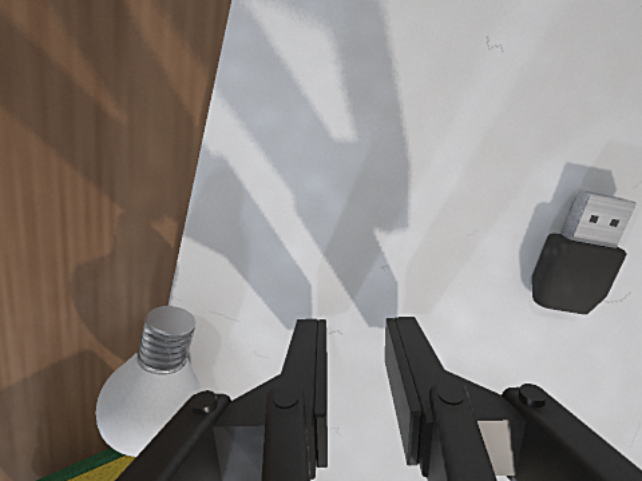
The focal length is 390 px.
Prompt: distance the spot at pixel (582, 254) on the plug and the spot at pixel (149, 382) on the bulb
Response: 10.9 cm

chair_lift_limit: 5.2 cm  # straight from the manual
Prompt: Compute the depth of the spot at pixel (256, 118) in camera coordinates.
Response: 9.1 cm

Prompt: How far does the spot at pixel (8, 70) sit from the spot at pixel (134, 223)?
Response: 4.4 cm

